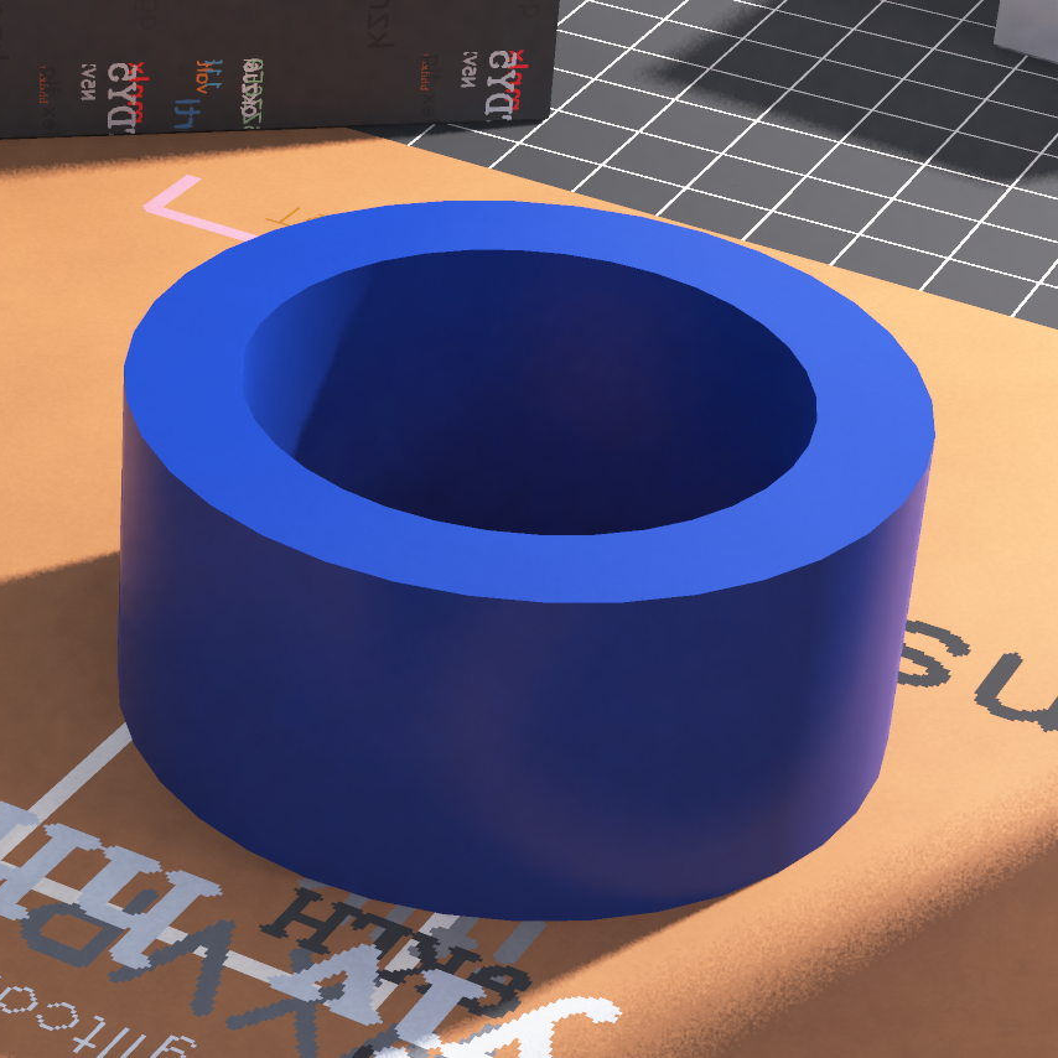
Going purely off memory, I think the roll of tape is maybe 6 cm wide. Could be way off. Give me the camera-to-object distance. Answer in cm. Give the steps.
Physical size ≈ 10.3 cm
Edge pixels: (120, 528), (909, 593)
Apparent size = √((909 − 120)² + (593 − 528)²) = 792 px
Focal length ≈ 3710 px
Distance from the camera = focal length × physical size ÷ apparent size = 3710 × 10.3 ÷ 792 = 48.2 cm
